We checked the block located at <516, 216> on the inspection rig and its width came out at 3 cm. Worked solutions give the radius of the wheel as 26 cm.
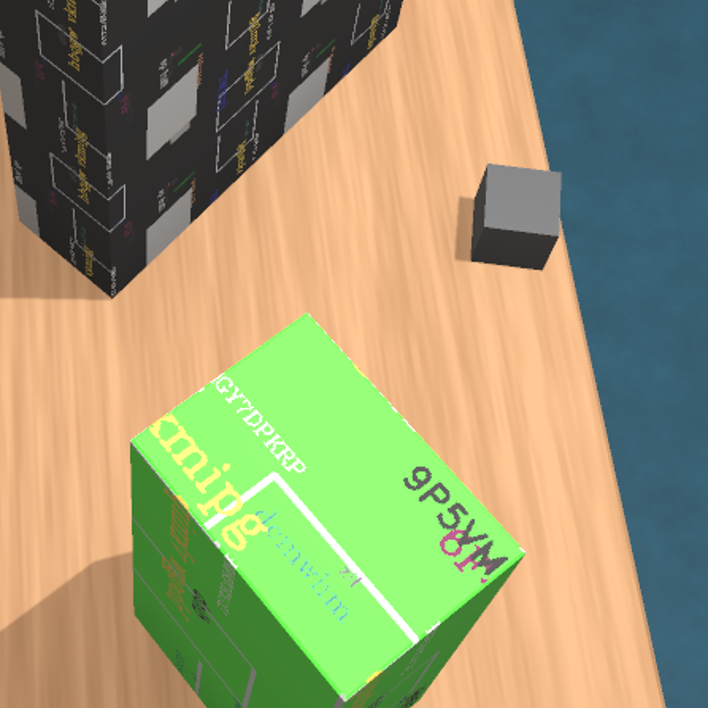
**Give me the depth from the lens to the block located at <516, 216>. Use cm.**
~56 cm

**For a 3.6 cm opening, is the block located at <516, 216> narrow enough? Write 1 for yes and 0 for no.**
1

